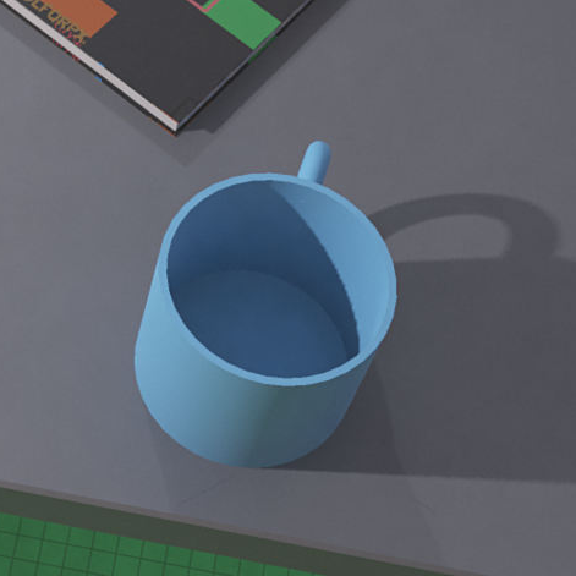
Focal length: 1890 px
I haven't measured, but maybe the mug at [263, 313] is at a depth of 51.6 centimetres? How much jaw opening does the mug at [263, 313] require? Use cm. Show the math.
Depth: about 73.1 cm
Opposite edges: (139, 389), (386, 246)
Size in the image = sqrt((386 - 139)^2 + (389 - 246)^2) = 285 px
Physical size = depth * size in the image / focal length = 73.1 * 285 / 1890 = 11.0 cm
